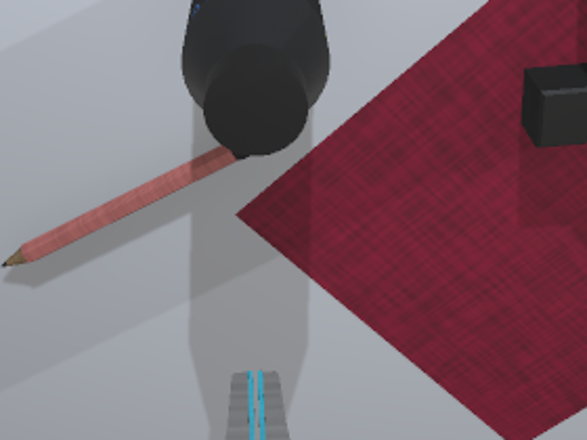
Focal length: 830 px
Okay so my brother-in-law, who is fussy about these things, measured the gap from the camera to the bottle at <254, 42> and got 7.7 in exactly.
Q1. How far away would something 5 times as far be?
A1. 38.5 in.

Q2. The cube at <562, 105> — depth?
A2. 10.6 in.

